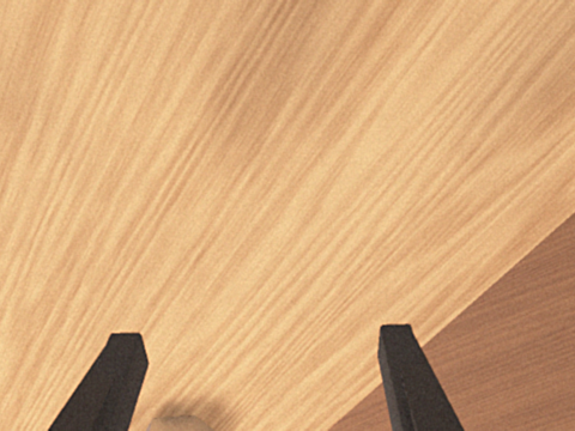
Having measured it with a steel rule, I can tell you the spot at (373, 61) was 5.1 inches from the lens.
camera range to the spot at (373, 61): 5.1 inches
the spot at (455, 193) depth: 6 inches
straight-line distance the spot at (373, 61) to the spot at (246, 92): 1.4 inches
